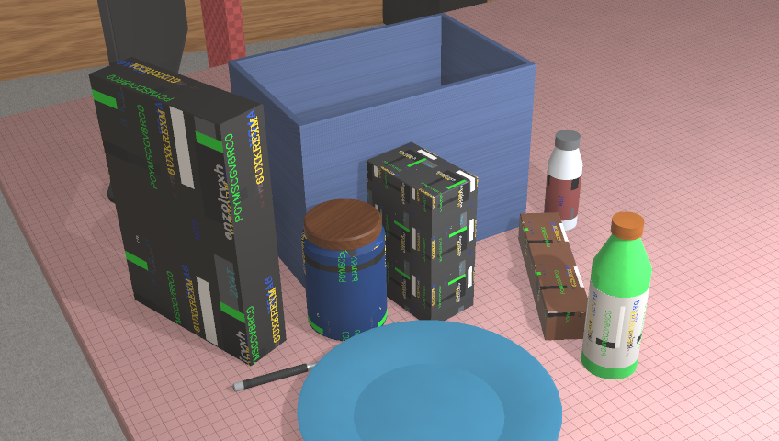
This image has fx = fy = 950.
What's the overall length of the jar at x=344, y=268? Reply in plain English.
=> Maybe 150 millimeters.
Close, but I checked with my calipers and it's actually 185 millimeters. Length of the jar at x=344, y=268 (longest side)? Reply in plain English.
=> It's 185 millimeters long.
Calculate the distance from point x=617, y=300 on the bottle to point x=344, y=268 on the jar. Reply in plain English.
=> 335 millimeters
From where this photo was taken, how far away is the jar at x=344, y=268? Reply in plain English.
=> 1192 millimeters.
